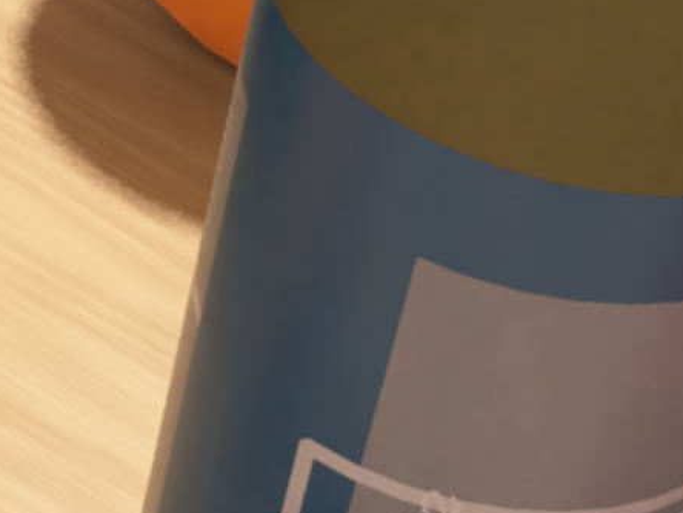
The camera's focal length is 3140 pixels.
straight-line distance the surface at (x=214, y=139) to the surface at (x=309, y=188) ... 186 mm
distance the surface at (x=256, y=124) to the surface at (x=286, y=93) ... 8 mm
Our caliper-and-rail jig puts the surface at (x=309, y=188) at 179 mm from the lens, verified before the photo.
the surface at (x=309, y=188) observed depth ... 179 mm
